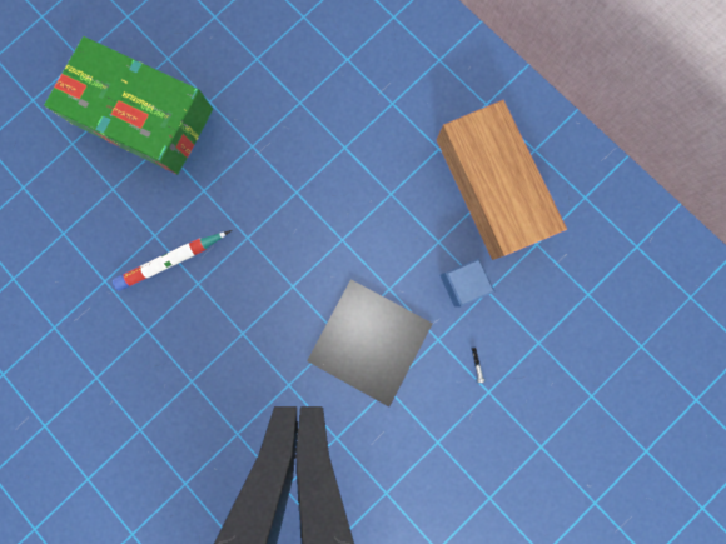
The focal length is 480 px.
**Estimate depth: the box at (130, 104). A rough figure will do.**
32 centimetres.

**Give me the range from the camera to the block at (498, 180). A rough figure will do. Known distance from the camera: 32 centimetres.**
32 centimetres.

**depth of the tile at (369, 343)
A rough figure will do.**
34 centimetres.

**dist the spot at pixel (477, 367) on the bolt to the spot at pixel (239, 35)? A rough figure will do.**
31 centimetres.

